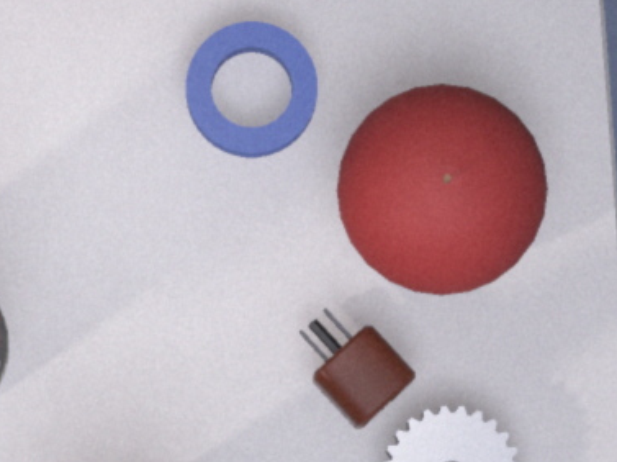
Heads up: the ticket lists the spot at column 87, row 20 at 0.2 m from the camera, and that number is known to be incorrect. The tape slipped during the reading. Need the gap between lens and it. Close to 1.92 m.
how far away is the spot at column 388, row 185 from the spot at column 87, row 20 Approximately 0.16 m.
